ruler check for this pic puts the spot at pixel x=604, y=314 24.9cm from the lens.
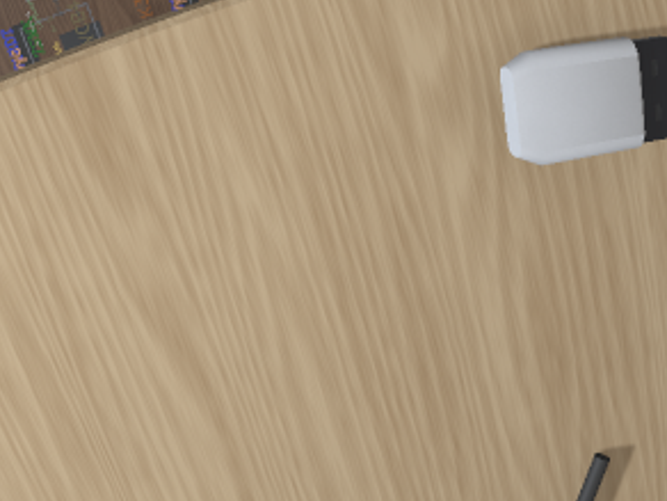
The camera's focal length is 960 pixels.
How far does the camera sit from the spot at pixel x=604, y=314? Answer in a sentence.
It's 24.9cm away.

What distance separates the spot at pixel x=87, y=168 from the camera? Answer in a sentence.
The camera is 20.9cm from the spot at pixel x=87, y=168.

